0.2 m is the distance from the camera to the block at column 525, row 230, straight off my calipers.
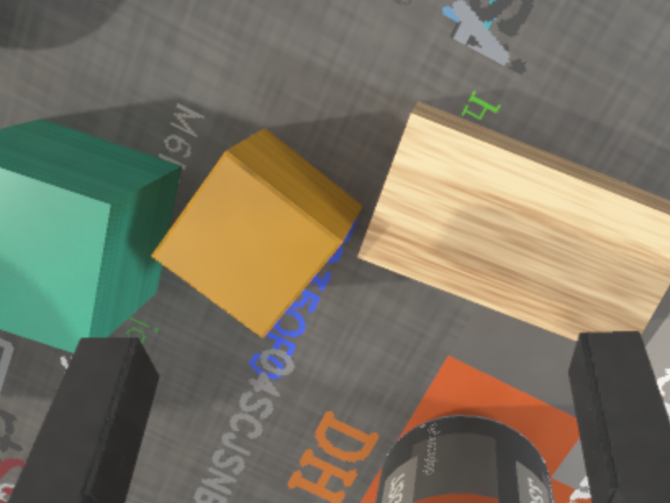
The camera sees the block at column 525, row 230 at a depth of 0.2 m.
